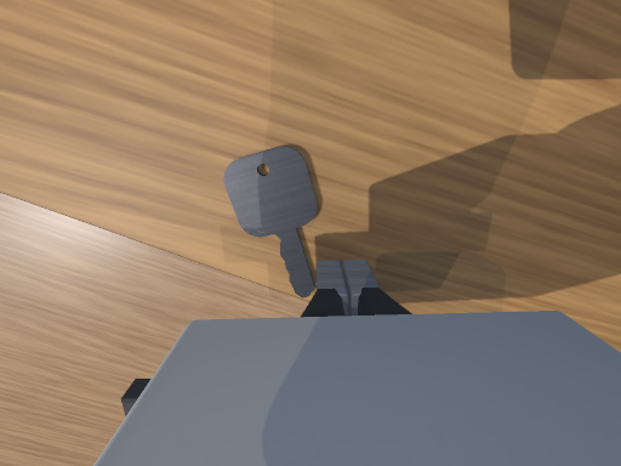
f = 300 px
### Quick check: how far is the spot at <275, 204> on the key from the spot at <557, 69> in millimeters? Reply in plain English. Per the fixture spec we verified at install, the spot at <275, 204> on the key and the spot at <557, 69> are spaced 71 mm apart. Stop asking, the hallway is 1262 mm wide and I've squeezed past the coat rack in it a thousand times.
71 mm

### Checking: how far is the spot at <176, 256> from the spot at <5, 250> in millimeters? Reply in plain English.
I get 43 mm.

